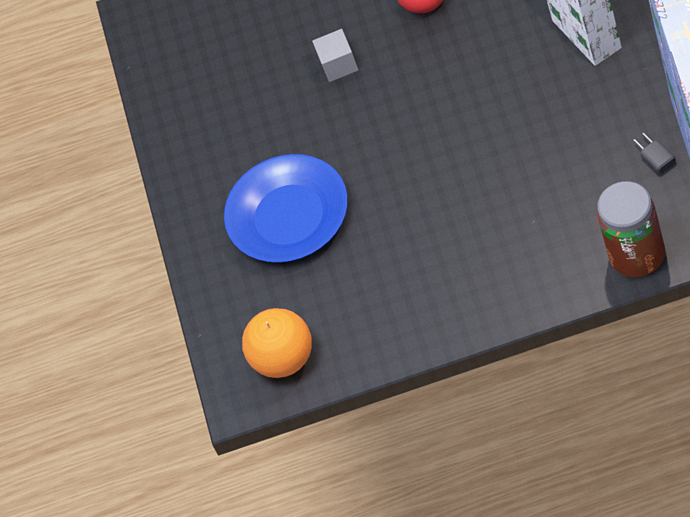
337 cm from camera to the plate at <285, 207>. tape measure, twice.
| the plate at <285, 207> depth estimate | 337 cm. |
